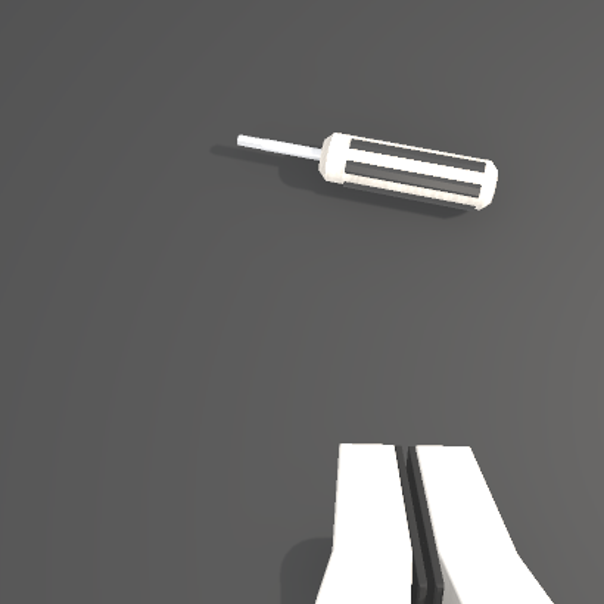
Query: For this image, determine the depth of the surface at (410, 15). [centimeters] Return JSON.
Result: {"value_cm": 29.5}
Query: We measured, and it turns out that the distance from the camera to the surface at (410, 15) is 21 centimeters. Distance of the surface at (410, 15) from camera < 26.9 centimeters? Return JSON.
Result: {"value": true}
